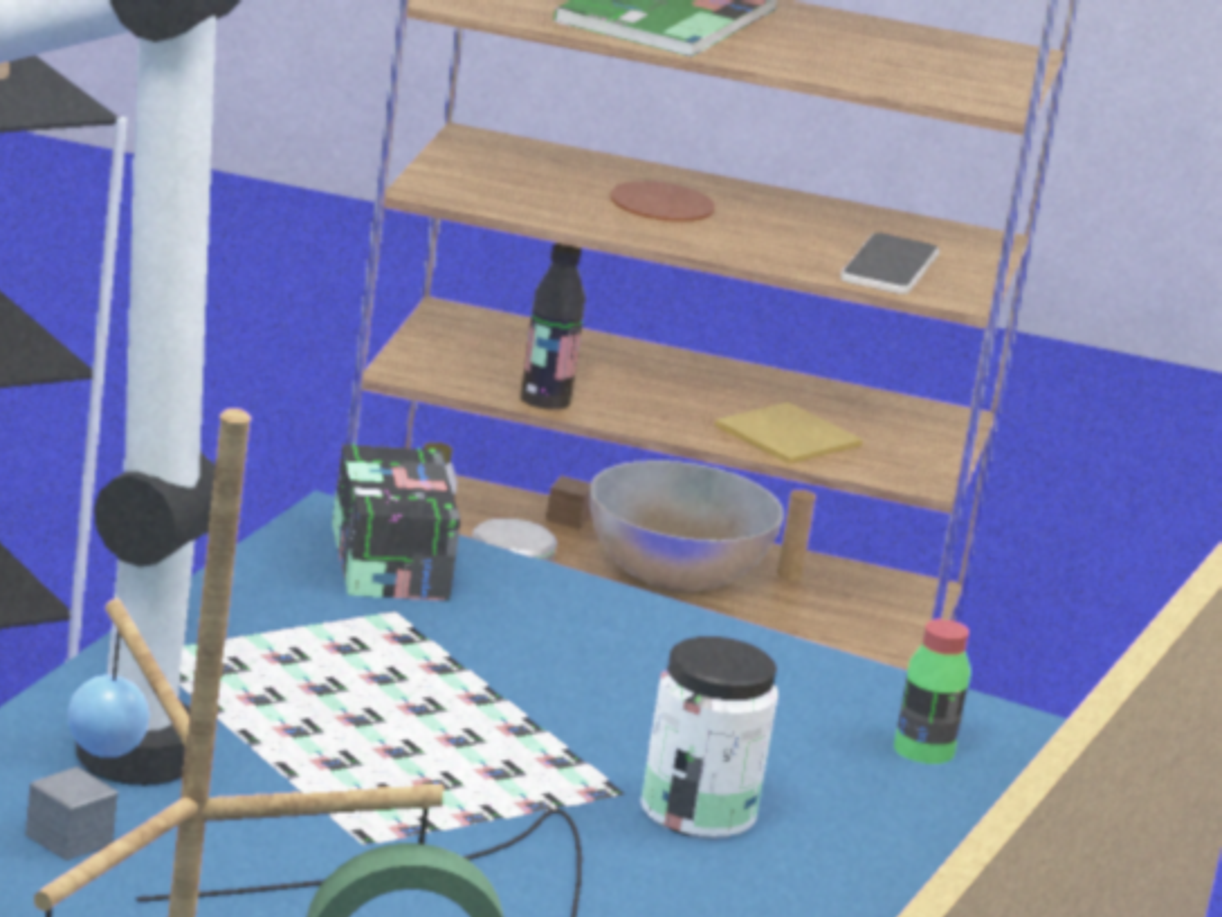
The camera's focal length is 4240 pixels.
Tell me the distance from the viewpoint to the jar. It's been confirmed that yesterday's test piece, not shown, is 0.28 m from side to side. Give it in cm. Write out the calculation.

True span ≈ 7.5 cm
Edges: (655, 728), (768, 747)
Apparent span = sqrt((768 - 655)^2 + (747 - 728)^2) = 115 px
Depth = focal length * true span / apparent span = 4240 * 7.5 / 115 = 276.5 cm
